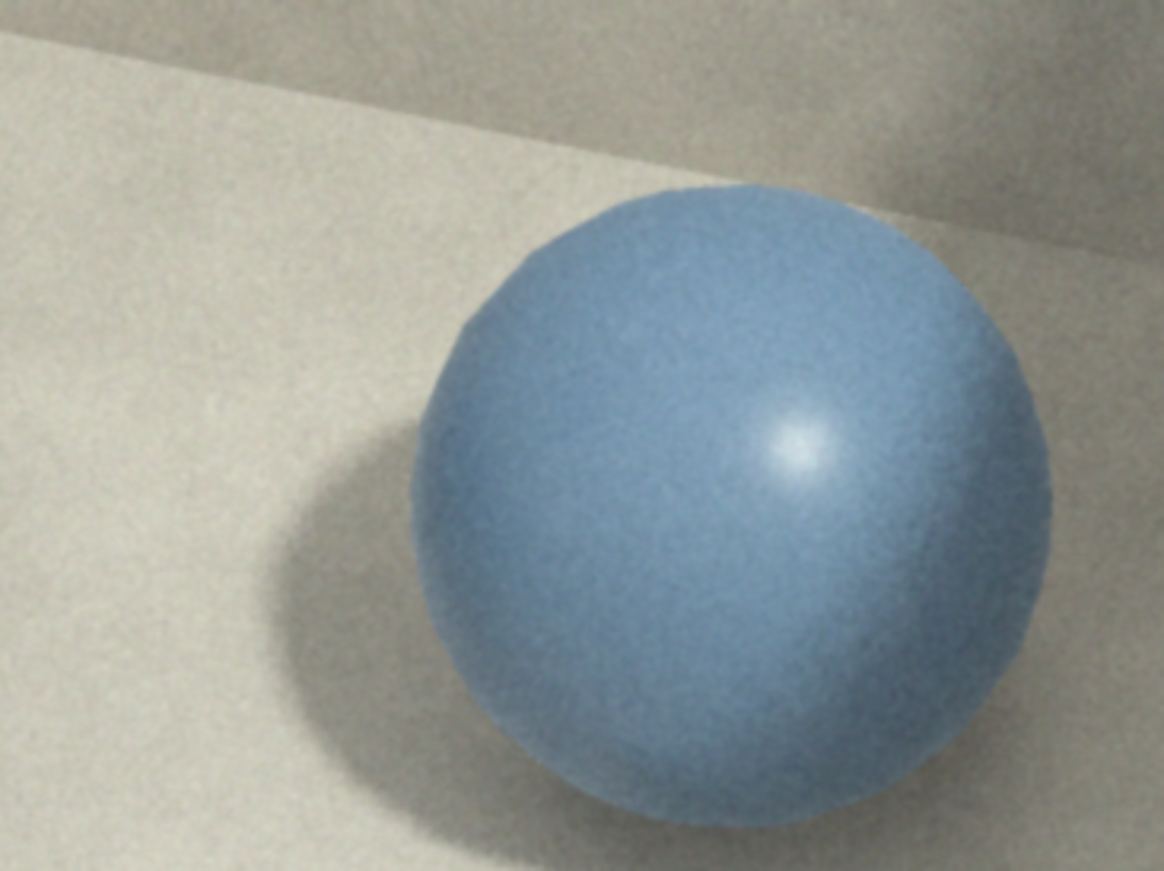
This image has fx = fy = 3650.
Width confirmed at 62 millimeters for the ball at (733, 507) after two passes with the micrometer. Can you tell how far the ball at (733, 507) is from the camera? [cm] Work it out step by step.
True size ≈ 6.2 cm (given)
Edges: (411, 505), (1051, 505)
Size in the image = 1051 − 411 = 640 px
Distance = focal length × true size ÷ size in the image = 3650 × 6.2 ÷ 640 = 35.4 cm
